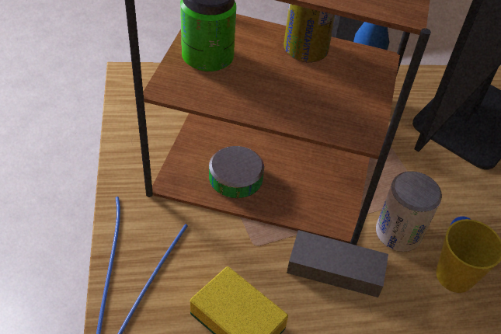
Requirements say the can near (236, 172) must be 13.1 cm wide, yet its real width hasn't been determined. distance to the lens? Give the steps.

Real span ≈ 8.2 cm
Edges: (209, 172), (263, 172)
Span in pixels = 263 − 209 = 54 px
Focal length ≈ 600 px
Distance = focal length × real span ÷ span in pixels = 600 × 8.2 ÷ 54 = 91.1 cm
